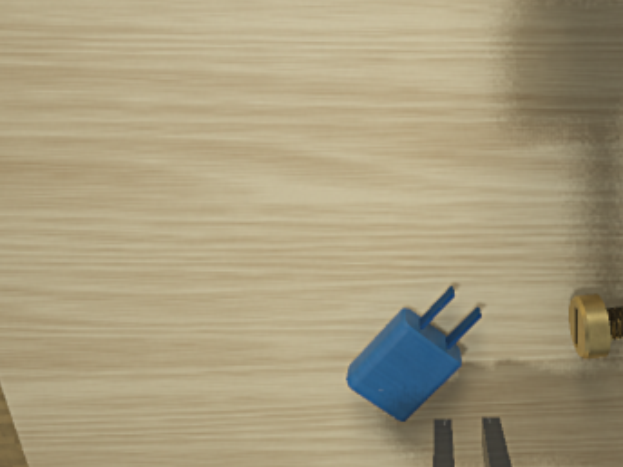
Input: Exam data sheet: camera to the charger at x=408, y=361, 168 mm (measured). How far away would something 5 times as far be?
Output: That comes to 840 mm.
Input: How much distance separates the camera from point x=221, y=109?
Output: The depth is 167 mm.
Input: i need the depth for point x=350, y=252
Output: The depth is 174 mm.
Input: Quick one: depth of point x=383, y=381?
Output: Depth: 172 mm.
